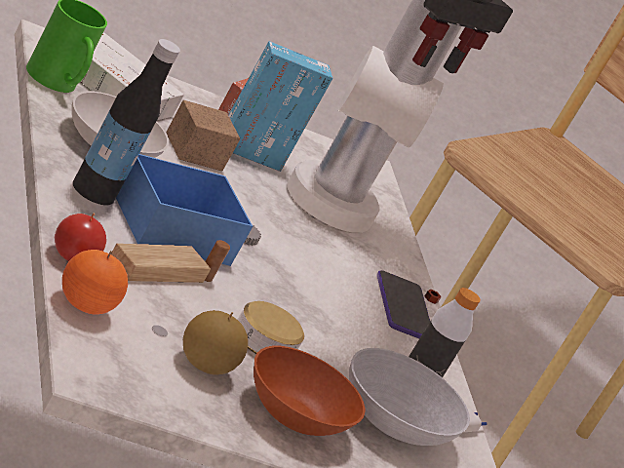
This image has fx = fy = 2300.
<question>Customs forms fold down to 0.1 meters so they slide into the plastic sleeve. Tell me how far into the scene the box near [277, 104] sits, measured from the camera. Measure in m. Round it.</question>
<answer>3.3 meters</answer>
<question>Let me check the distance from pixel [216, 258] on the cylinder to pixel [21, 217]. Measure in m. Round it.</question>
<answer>1.3 meters</answer>
